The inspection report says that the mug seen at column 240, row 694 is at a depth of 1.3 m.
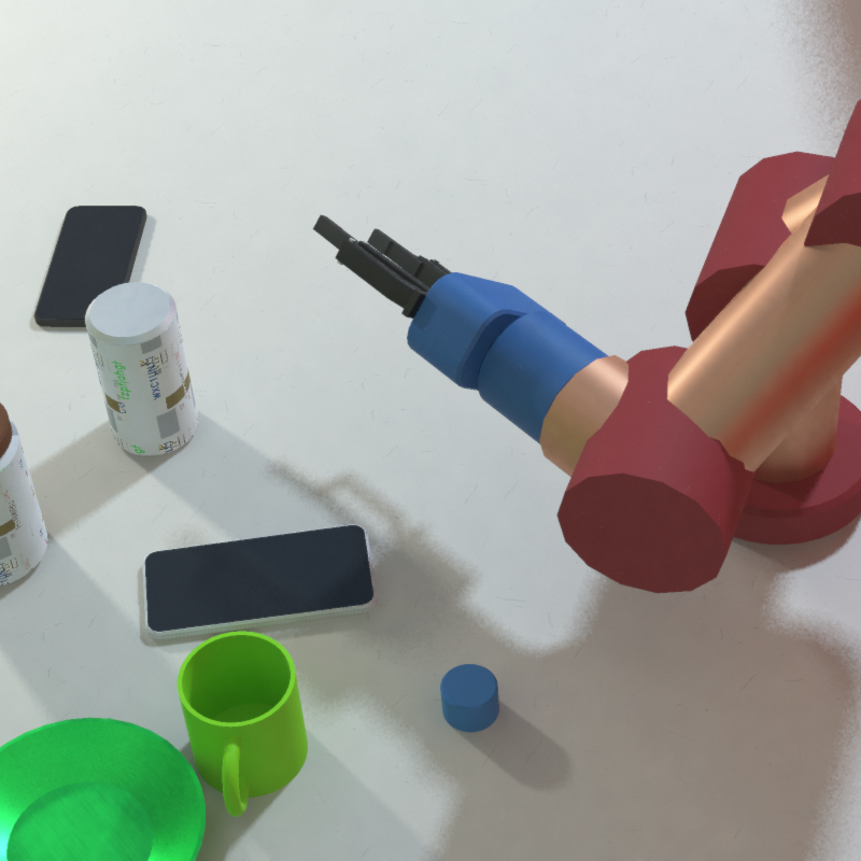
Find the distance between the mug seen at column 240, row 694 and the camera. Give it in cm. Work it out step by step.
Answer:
Distance = 130.0 cm (as stated)
So the depth is 130.0 cm.
